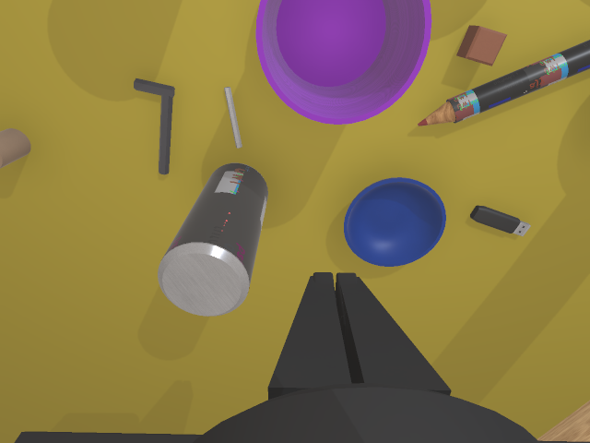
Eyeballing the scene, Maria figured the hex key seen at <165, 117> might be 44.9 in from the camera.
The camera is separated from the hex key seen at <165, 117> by 11.6 in.
